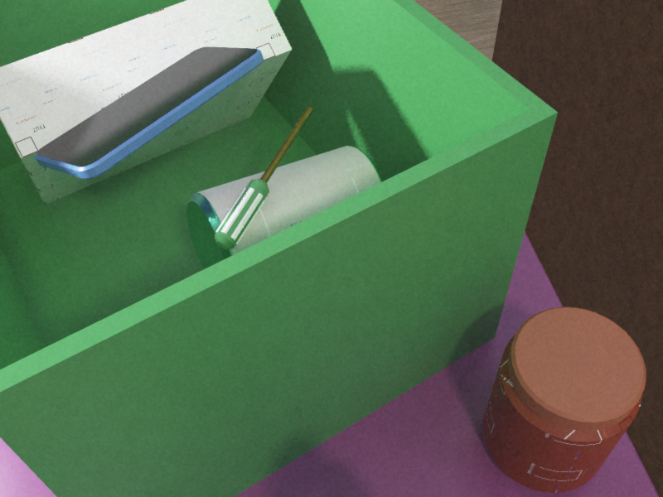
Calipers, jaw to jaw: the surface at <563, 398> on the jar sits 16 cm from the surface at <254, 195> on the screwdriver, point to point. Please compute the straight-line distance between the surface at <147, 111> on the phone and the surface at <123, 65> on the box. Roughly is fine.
6 cm
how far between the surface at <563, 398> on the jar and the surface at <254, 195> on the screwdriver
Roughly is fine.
16 cm
